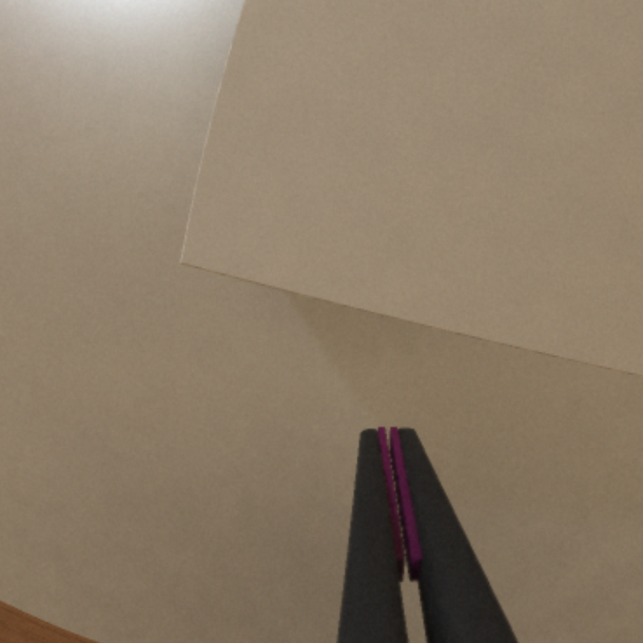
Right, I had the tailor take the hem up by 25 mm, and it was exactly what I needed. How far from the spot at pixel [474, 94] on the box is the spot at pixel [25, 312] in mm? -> 291
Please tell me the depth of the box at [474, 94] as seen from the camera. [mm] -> 133
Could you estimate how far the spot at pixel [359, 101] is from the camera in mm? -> 136
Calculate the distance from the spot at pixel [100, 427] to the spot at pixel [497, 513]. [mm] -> 273
